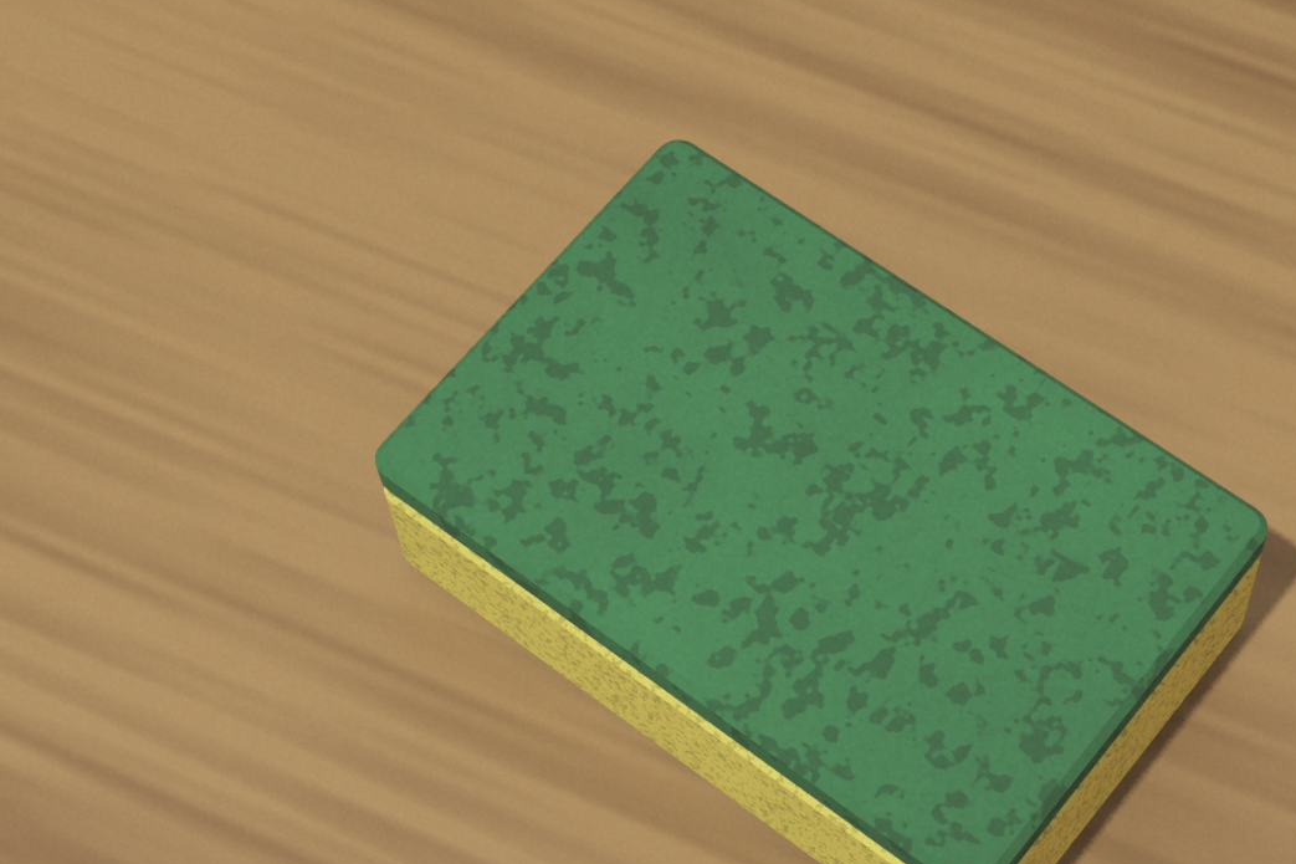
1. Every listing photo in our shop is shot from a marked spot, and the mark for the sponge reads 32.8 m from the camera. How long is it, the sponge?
about 8.8 cm
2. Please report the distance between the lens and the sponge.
That 32.8 m doesn't fit this picture. I'd estimate 32.8 cm.
